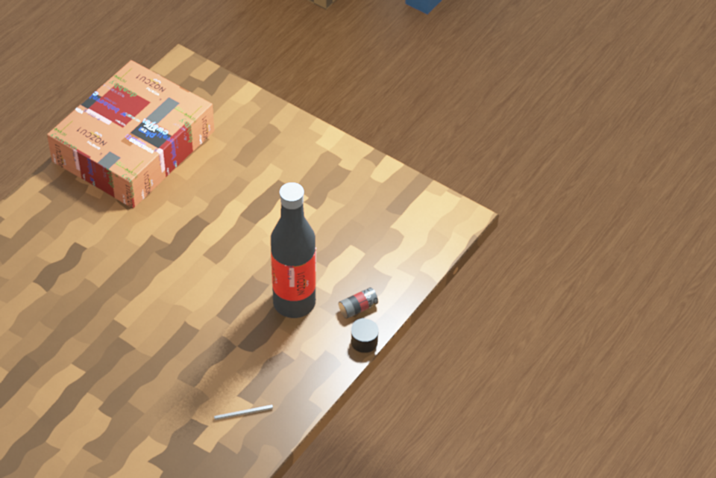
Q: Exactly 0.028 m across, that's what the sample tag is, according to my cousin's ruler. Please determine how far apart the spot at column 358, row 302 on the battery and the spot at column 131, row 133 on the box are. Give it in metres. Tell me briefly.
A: My estimate is 0.43 m.
